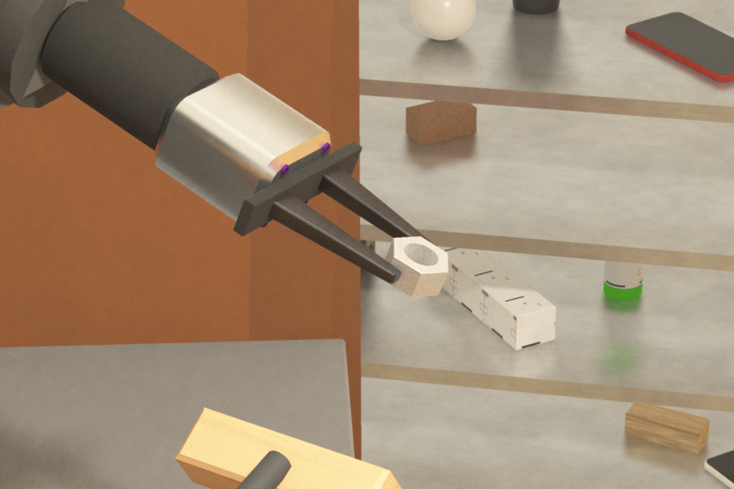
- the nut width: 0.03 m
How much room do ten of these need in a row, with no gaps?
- 0.3 m
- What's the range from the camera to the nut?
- 1.32 m
